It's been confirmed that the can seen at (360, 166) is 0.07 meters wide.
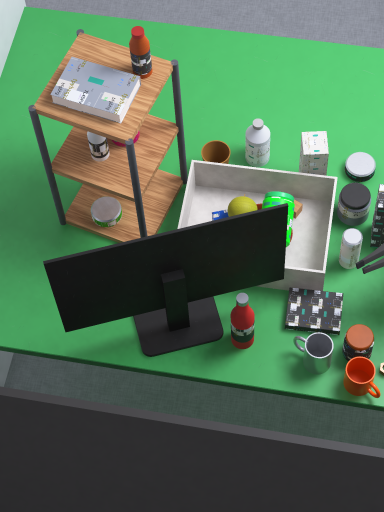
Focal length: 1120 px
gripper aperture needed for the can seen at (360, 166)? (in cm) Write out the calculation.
Physical size = 7.0 cm (given)
Answer: 7.0 cm
